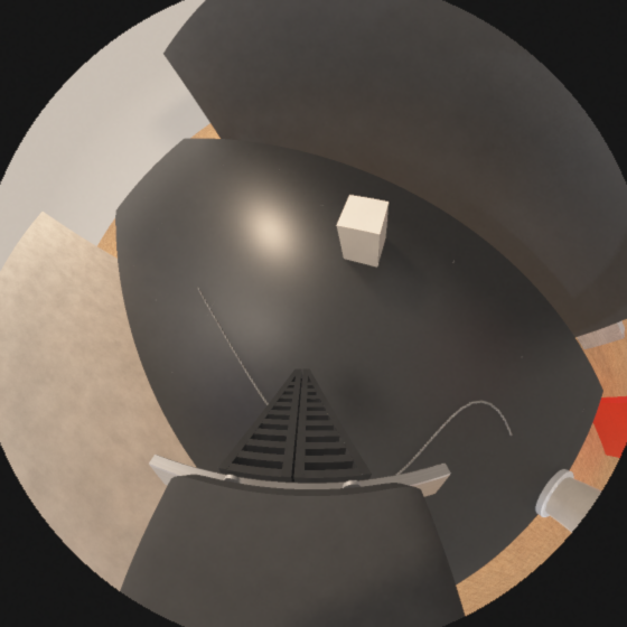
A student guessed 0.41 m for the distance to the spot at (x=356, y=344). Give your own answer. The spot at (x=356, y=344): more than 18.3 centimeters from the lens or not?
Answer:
Yes
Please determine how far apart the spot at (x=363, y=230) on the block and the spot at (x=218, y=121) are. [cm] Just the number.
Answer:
125.6
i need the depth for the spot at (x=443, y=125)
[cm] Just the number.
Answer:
24.2
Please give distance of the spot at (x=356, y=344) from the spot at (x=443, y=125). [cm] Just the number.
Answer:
46.2
